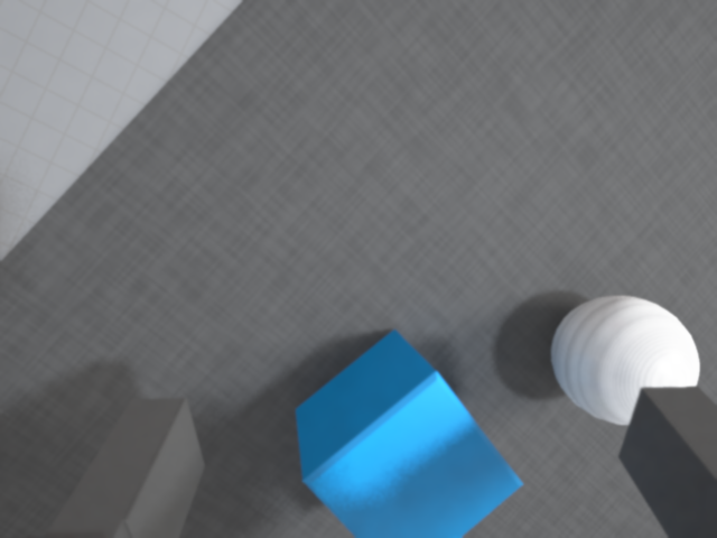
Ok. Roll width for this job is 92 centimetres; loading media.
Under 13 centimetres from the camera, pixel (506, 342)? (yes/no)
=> no
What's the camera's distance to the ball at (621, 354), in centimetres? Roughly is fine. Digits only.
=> 13
